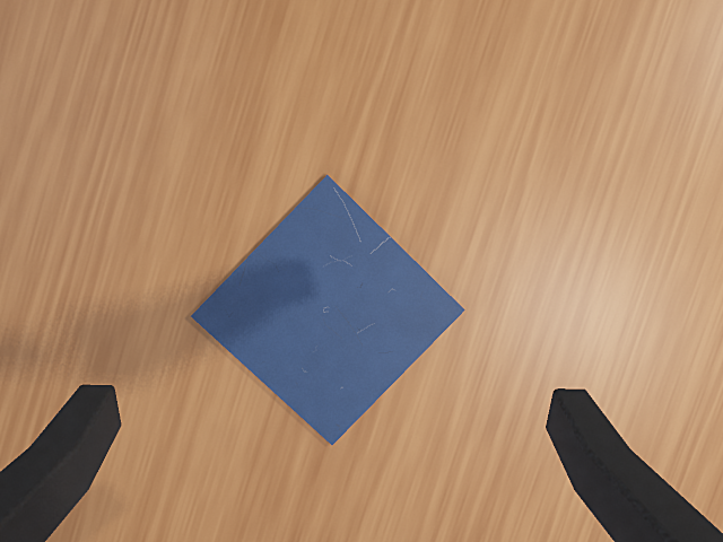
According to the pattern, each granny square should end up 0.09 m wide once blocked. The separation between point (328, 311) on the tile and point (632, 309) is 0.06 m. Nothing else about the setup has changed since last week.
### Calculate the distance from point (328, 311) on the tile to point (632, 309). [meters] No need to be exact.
From what you told me, 0.06 m.

